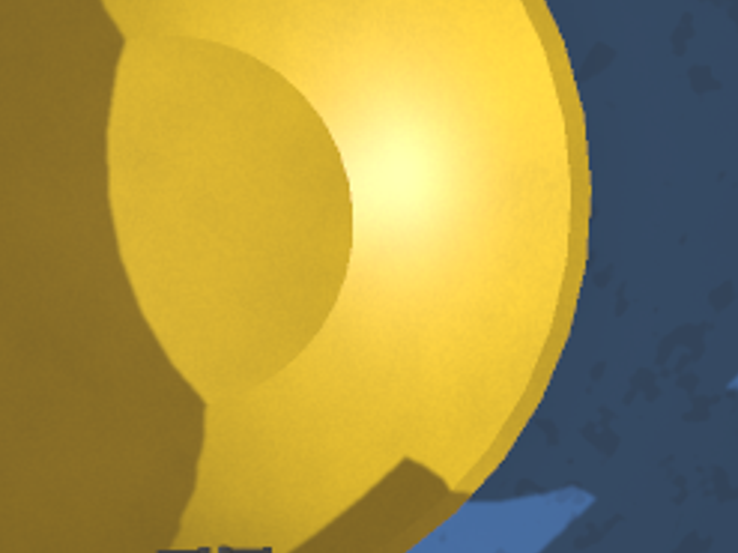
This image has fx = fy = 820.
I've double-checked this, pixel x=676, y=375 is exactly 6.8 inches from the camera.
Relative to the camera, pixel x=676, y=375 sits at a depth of 6.8 inches.
